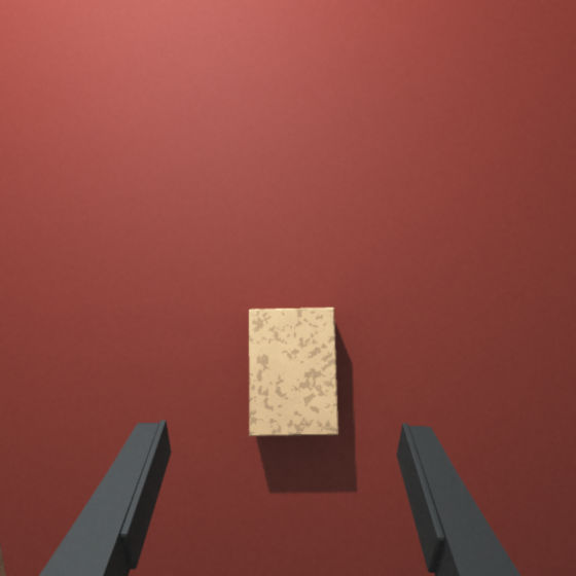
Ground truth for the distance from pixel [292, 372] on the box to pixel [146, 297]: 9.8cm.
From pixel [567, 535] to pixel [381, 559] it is 10cm.
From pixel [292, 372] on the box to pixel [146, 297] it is 9.8cm.
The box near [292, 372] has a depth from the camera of 22.3cm.
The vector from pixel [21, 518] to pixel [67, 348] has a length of 9.5cm.
